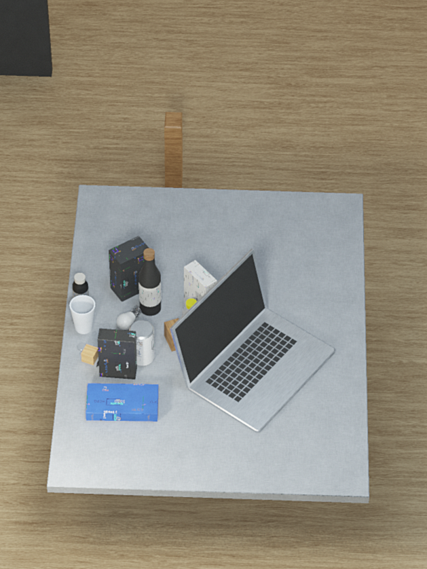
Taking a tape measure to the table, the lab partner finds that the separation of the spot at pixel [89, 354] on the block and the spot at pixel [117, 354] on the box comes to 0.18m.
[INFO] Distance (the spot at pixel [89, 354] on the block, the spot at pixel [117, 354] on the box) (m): 0.18
